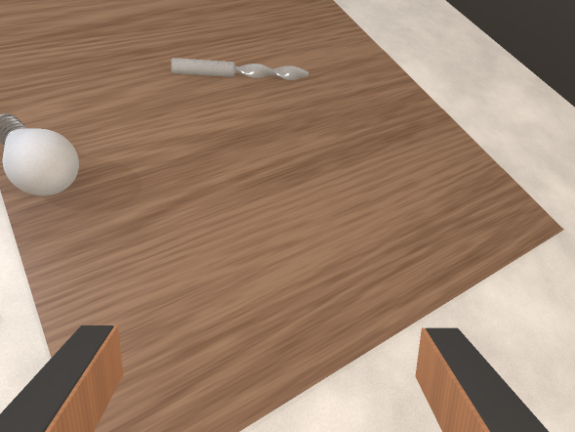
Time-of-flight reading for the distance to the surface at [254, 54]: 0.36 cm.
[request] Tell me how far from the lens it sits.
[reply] I think there's been a mix-up: it looks like 0.36 meters, not 0.36 cm.
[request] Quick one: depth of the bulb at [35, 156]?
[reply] 0.218 meters
